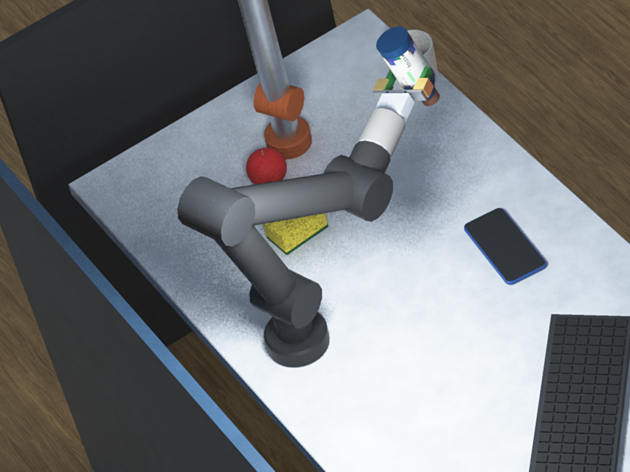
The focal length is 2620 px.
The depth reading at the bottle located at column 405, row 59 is 4.09 m.
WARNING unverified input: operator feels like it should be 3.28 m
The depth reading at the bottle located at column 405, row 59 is 4.09 m.
